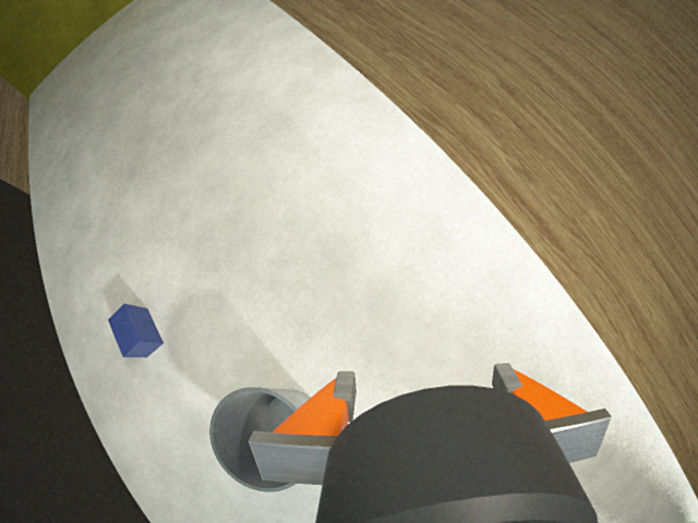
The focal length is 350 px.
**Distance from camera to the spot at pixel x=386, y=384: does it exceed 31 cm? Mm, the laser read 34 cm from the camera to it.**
Yes.

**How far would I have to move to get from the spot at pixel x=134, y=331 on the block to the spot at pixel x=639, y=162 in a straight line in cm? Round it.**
183 cm.

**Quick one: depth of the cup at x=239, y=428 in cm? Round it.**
29 cm.

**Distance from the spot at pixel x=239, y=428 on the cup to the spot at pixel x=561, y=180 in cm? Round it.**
138 cm.

